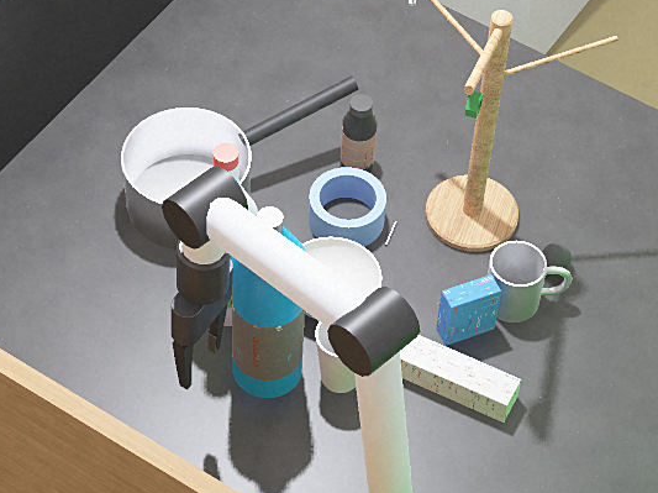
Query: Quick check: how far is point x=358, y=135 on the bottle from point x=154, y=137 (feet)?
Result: 0.9
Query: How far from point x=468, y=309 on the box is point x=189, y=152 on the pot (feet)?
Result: 1.6
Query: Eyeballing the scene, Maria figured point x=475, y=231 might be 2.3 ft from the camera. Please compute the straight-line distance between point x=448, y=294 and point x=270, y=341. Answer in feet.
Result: 0.8
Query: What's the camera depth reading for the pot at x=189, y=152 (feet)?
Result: 8.5
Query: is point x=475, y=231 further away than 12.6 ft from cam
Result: No.
